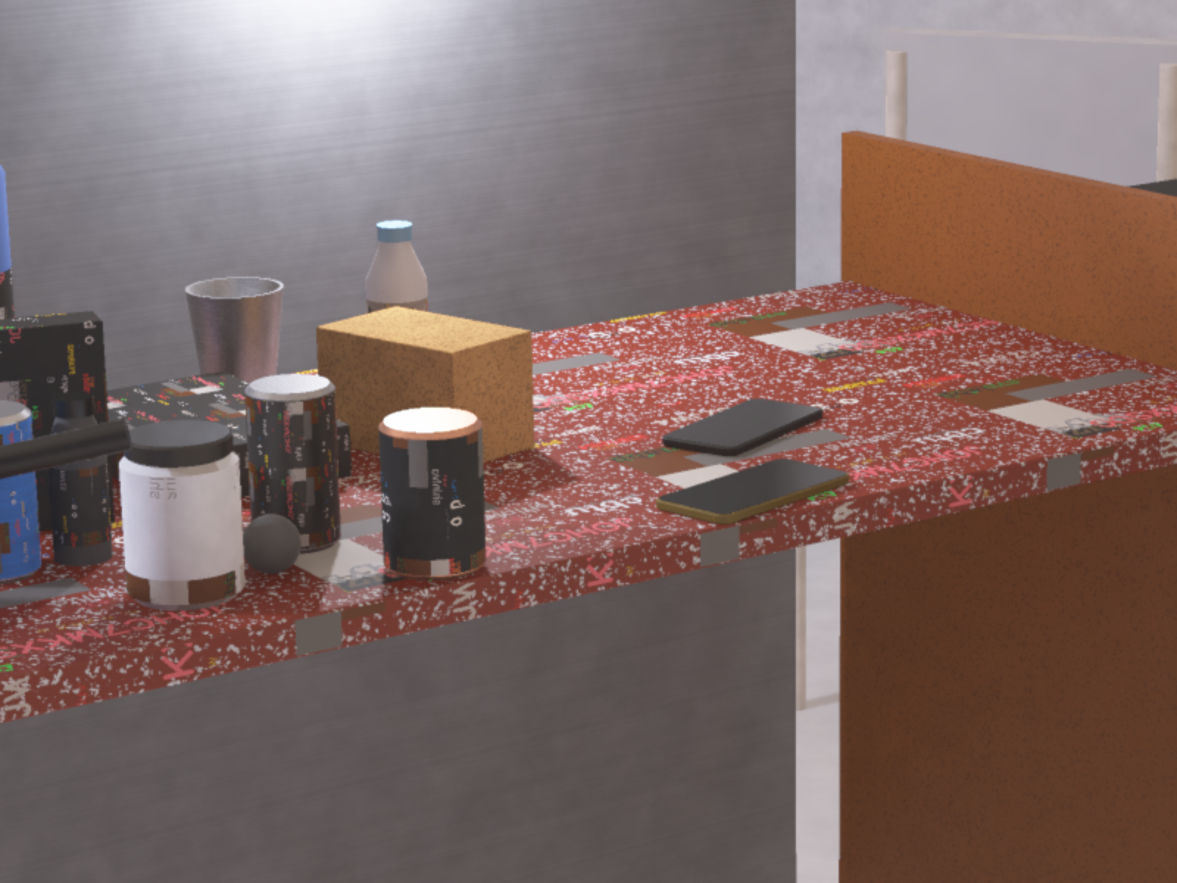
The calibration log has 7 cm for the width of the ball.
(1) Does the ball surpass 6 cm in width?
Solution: Yep
